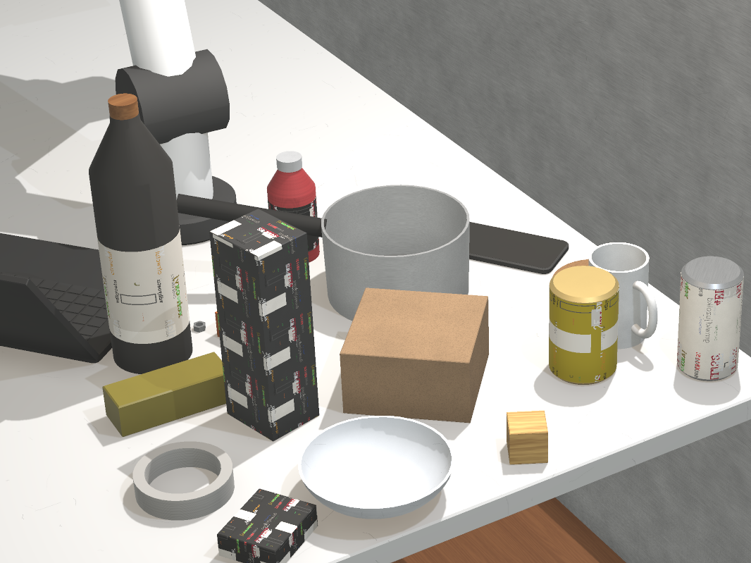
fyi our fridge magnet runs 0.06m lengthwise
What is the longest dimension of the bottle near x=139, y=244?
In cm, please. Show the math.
Distance from the camera ≈ 202.7 cm
Edges: (120, 93), (157, 369)
Span in pixels = sqrt((157 - 120)^2 + (369 - 93)^2) = 278 px
Focal length ≈ 1910 px
True span = distance from the camera * span in pixels / focal length = 202.7 * 278 / 1910 = 29.5 cm
